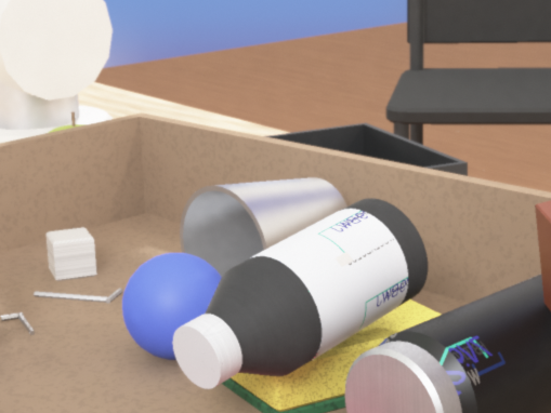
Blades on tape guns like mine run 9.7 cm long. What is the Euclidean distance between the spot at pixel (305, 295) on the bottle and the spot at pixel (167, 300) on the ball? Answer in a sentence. They're about 11.4 cm apart.
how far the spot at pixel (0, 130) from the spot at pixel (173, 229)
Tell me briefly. Roughly 25.9 cm.
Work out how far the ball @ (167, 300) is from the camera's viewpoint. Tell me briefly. 68.4 cm or so.
